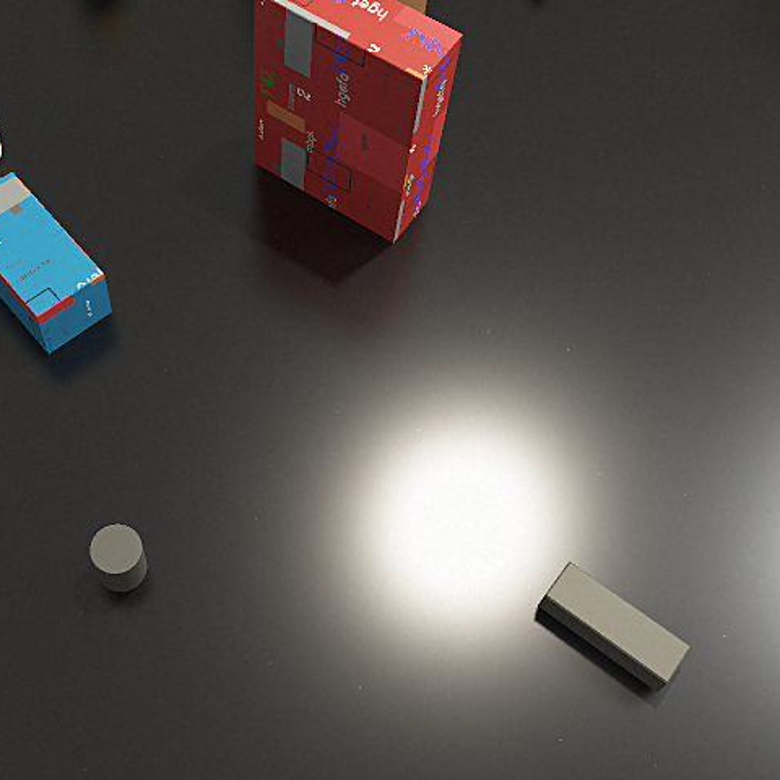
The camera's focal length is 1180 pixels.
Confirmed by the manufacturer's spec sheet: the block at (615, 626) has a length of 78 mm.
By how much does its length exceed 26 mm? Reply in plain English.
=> Going by the figure you gave, it's 52 mm.
